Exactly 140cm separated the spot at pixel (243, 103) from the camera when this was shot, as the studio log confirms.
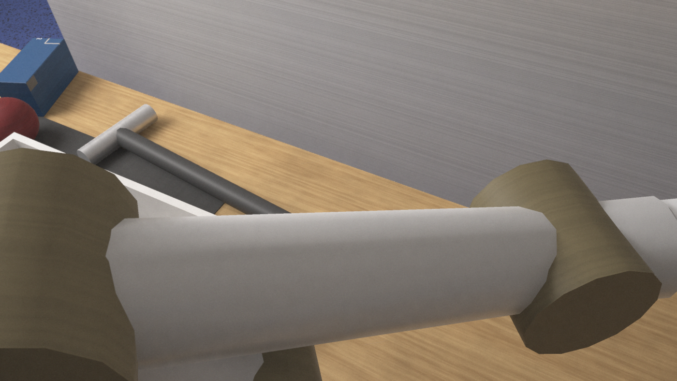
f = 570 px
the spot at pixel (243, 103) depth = 140cm
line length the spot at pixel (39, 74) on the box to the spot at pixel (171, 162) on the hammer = 30.7cm
